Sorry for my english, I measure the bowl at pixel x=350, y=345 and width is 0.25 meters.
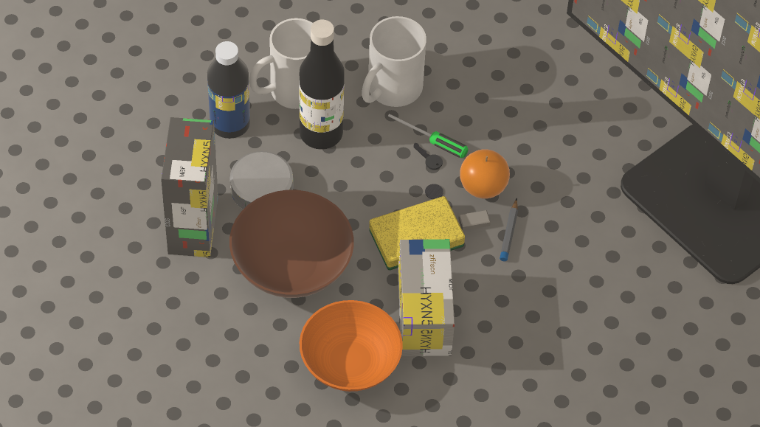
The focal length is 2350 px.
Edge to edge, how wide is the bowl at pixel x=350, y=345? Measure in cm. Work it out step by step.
True span = 25.0 cm (given)
No estimate is needed, so the answer is 25.0 cm.
